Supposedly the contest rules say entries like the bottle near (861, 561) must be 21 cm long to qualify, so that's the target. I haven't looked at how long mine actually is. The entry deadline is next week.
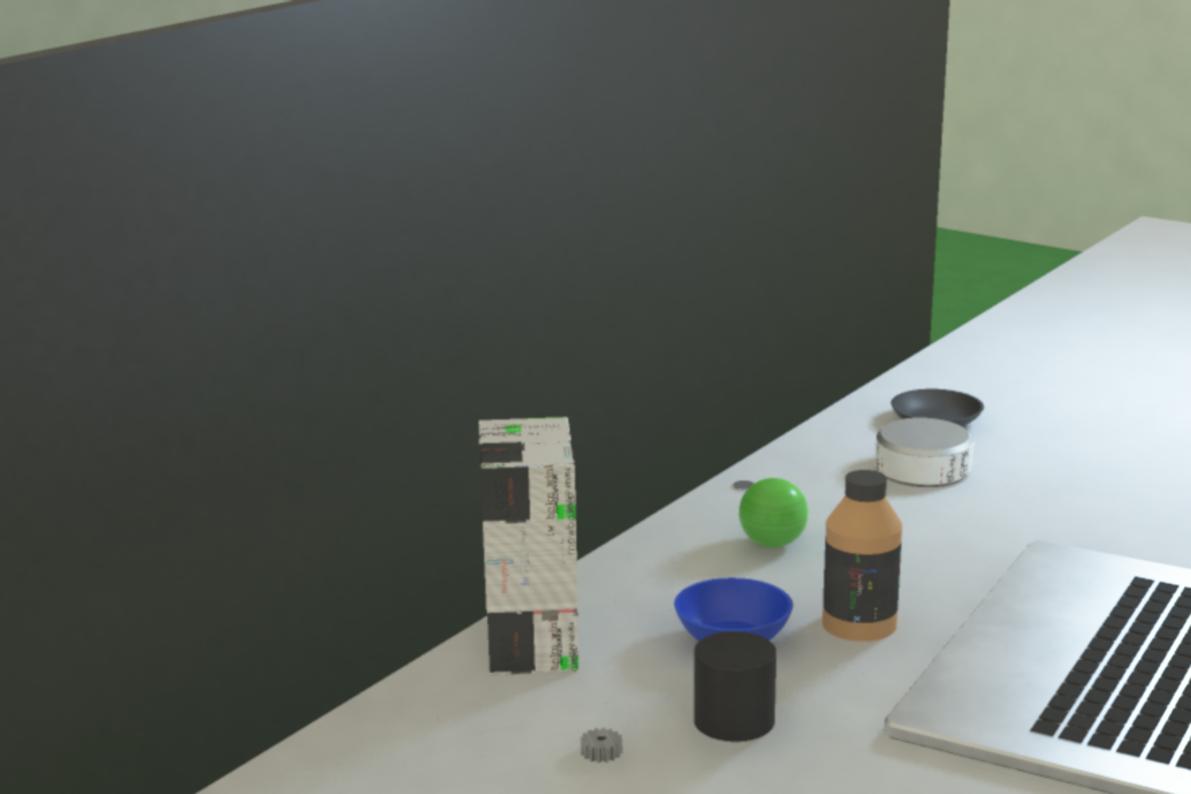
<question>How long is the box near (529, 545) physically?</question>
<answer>18 cm</answer>
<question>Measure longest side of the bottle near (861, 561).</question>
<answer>13 cm</answer>
